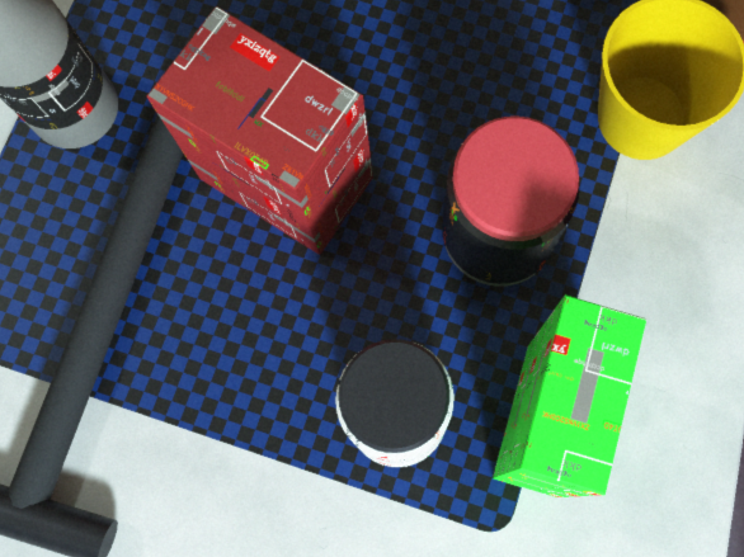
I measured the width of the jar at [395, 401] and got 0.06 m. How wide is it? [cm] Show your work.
Real size = 6.0 cm (from the question)
Answer: 6.0 cm
